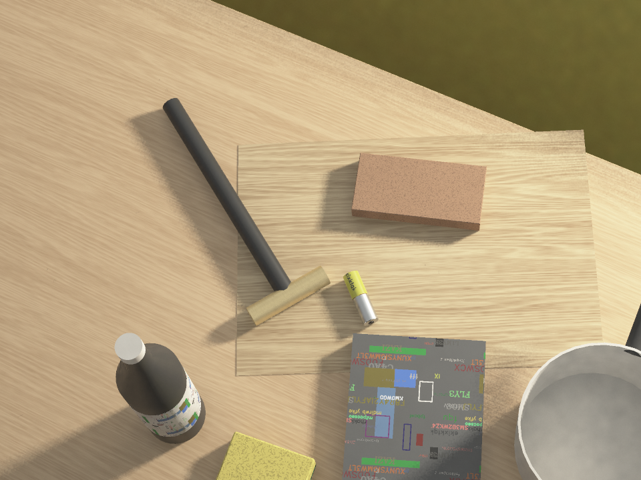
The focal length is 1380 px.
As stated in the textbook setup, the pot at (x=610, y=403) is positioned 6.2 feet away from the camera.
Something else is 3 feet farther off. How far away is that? 9.2 feet
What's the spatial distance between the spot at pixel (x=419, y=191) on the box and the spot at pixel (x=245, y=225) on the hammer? 0.8 feet
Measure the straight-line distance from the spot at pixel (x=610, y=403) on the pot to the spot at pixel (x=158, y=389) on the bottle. 2.1 feet
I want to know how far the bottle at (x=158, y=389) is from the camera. 5.6 feet
